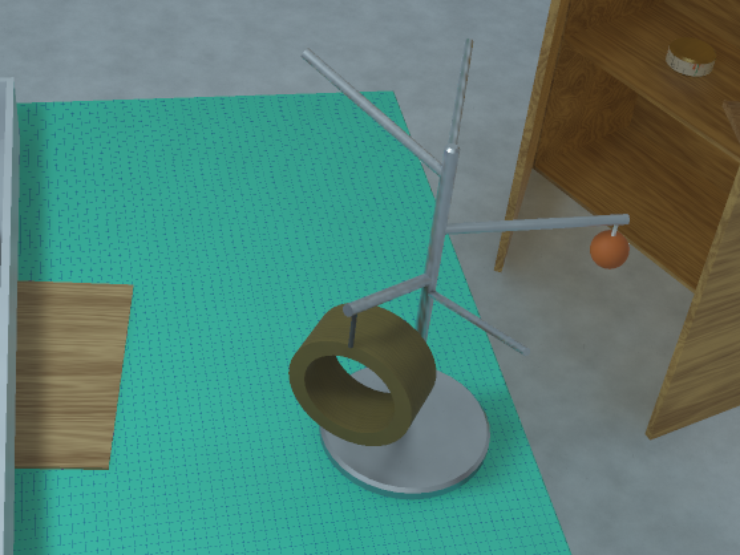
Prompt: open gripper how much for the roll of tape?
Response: 0.099 meters

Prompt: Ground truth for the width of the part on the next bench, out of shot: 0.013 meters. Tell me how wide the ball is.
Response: 0.029 meters

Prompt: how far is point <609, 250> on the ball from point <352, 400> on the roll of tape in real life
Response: 0.234 meters

